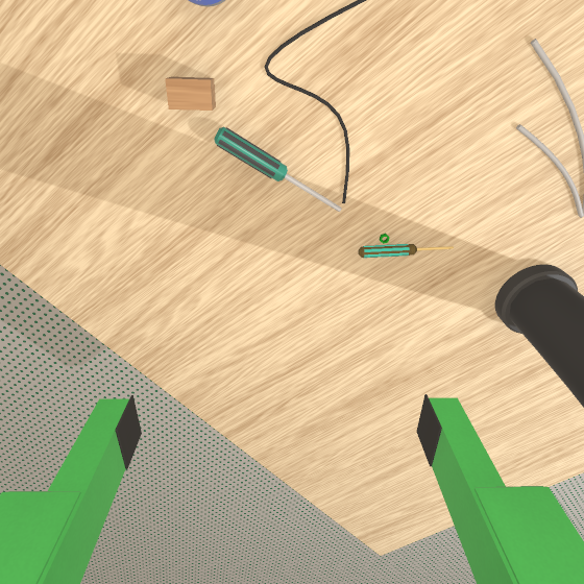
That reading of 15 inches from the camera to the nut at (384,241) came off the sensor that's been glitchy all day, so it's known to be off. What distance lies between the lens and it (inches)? Estimated at 17.6 inches.
